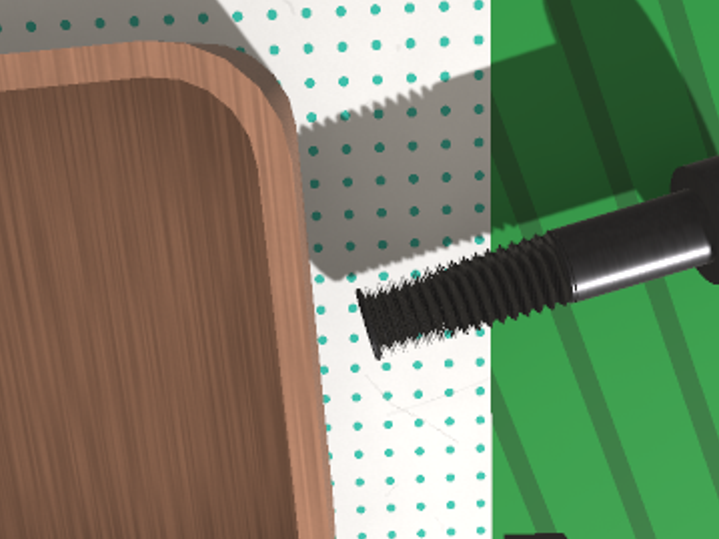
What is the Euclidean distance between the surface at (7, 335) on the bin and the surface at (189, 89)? Roughly 8.3cm.
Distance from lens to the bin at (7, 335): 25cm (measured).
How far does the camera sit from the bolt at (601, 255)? Roughly 23cm.
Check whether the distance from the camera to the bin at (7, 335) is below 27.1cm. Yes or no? Yes.
